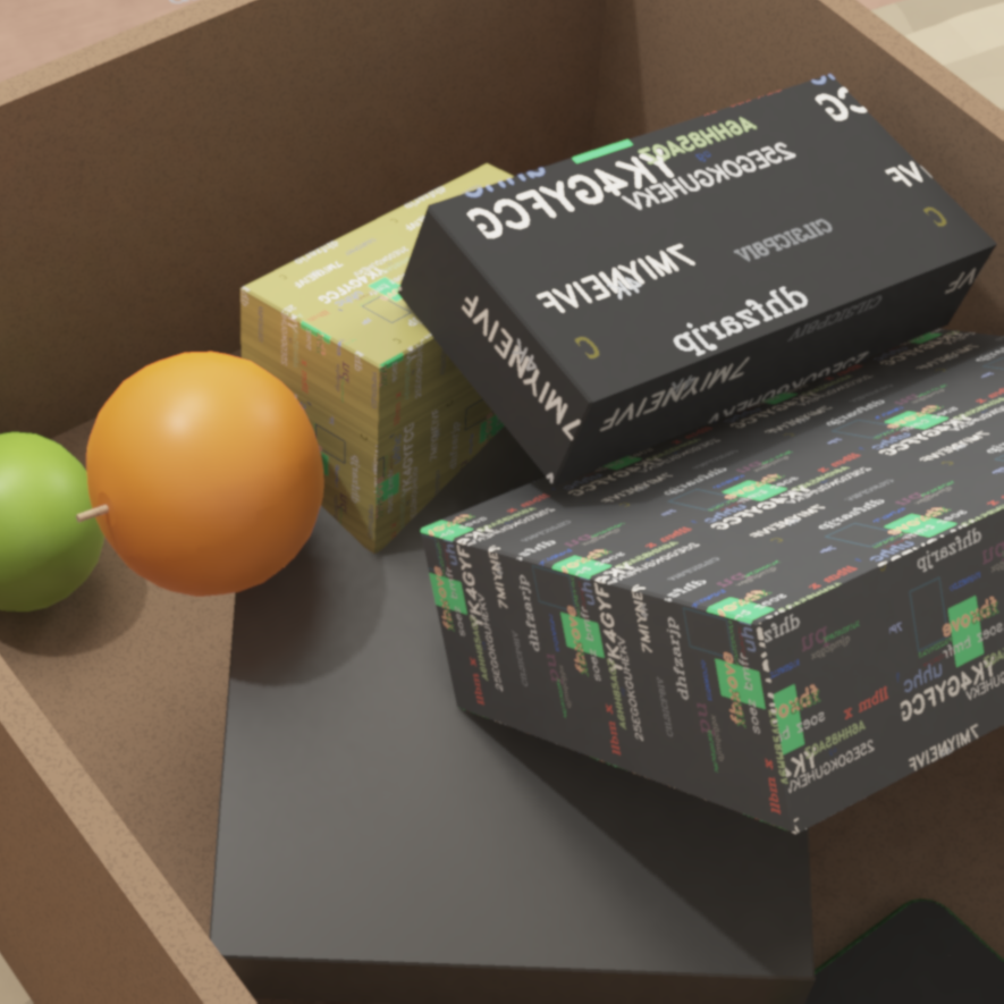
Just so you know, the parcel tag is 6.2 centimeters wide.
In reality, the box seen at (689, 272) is 9.5 centimeters wide.
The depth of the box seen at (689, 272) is 76.9 centimeters.
